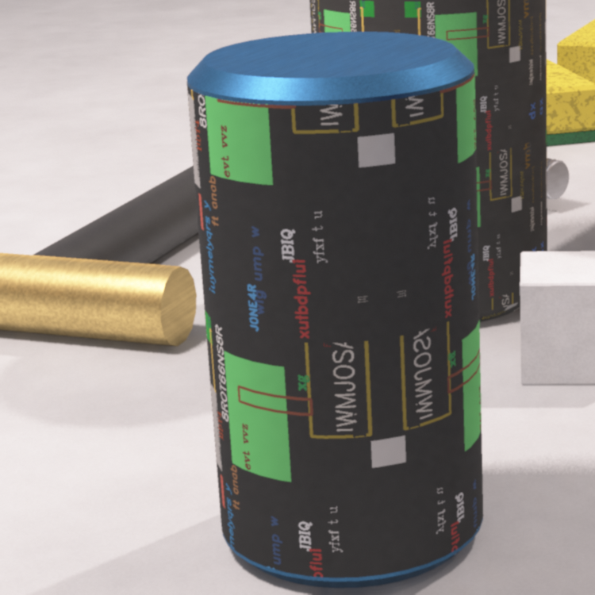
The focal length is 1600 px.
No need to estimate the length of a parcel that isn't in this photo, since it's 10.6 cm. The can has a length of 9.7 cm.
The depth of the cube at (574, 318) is 35.6 cm.
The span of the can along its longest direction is 9.7 cm.
